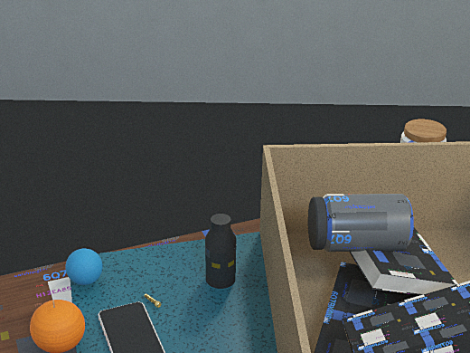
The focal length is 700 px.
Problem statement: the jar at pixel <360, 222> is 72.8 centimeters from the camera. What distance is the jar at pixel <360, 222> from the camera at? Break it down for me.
Depth = 72.8 cm (as stated)
There's nothing to calculate: the depth is 72.8 cm.
